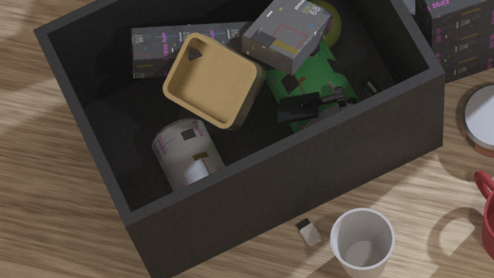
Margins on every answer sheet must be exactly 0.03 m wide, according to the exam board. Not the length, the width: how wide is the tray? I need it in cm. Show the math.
Distance from the camera ≈ 183.9 cm
Edge pixels: (175, 60), (253, 103)
Size in the image = sqrt((253 - 175)^2 + (103 - 60)^2) = 89 px
Focal length ≈ 1650 px
Physical size = distance from the camera * size in the image / focal length = 183.9 * 89 / 1650 = 9.9 cm
